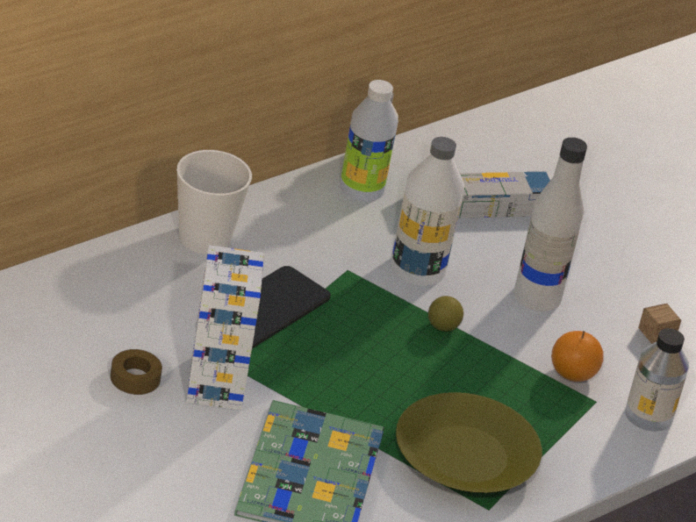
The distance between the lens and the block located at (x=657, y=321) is 3.28 m.
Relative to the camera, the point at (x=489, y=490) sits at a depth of 3.01 m.
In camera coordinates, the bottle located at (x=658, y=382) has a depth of 3.13 m.
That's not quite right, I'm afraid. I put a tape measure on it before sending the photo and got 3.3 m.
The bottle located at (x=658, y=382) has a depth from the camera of 3.3 m.
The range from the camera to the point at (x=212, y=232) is 3.46 m.
